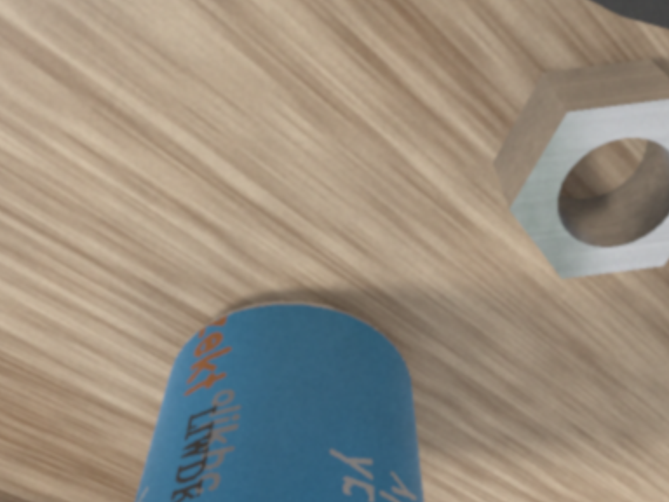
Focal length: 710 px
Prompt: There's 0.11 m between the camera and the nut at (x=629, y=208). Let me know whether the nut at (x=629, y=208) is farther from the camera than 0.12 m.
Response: no

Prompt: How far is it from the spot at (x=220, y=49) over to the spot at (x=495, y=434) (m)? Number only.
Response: 0.1

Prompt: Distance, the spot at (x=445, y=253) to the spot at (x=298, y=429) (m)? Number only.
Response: 0.04

